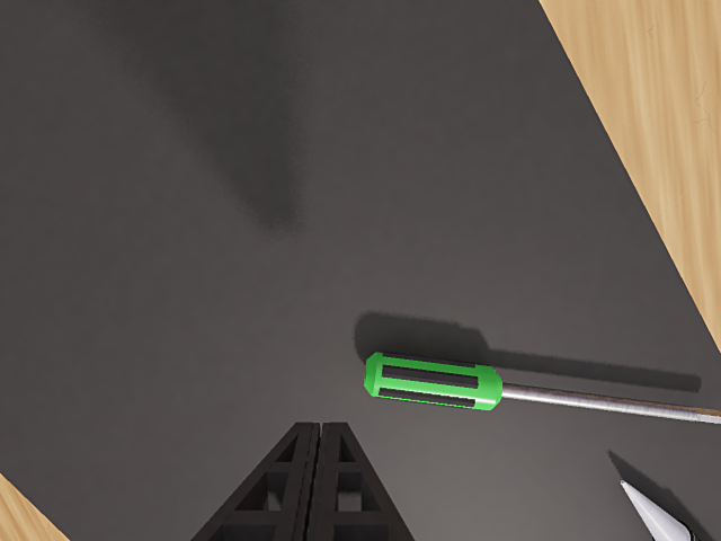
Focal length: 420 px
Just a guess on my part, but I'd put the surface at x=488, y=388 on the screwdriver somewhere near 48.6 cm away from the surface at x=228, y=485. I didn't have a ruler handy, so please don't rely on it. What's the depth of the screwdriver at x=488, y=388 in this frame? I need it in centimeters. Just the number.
14.4
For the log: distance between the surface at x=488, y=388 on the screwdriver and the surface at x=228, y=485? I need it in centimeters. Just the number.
11.3
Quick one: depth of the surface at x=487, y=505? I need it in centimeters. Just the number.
17.3
